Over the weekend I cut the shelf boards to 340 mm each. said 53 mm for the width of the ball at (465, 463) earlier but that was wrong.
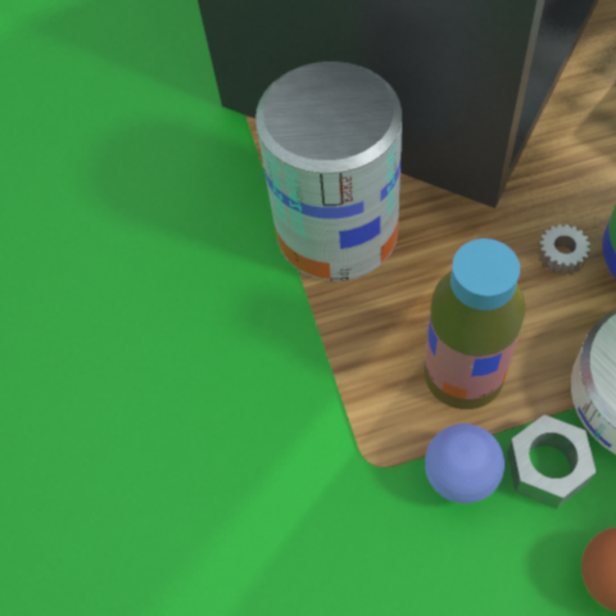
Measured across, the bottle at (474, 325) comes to 43 mm.
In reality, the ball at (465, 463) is 38 mm wide.
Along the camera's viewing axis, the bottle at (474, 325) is 392 mm out.
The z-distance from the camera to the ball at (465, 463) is 411 mm.
